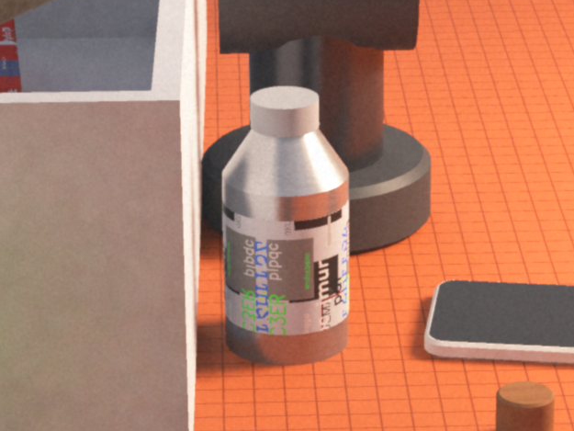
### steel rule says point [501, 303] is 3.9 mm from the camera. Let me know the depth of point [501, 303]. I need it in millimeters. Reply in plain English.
That 3.9 mm doesn't fit this picture. I'd estimate 1199 mm.

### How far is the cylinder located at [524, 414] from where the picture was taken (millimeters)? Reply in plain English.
About 1075 mm.

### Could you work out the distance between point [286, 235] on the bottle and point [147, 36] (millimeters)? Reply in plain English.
About 473 mm, straight-line.

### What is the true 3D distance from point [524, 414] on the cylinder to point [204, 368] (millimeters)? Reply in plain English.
About 159 mm apart.

